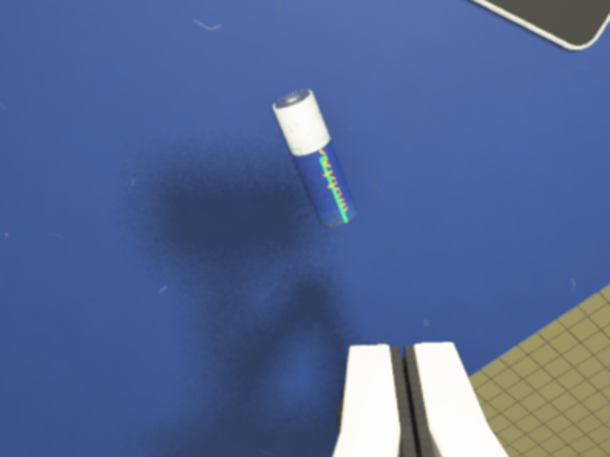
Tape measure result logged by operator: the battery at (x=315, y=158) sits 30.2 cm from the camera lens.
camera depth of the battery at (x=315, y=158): 30.2 cm
